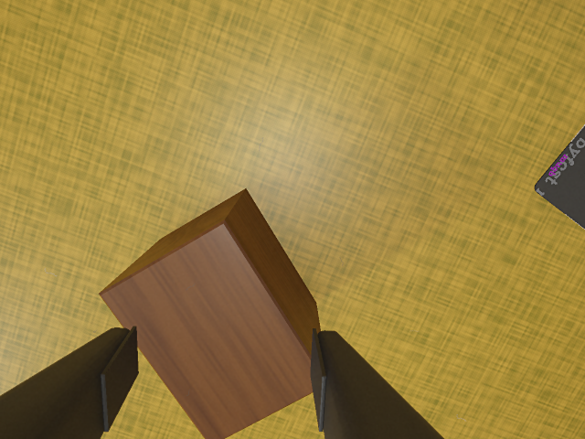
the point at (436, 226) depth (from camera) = 21.6cm
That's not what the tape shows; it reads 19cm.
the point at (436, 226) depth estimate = 19cm
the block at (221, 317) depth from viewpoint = 12.9cm
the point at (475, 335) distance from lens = 20.2cm
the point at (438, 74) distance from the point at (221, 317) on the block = 13cm
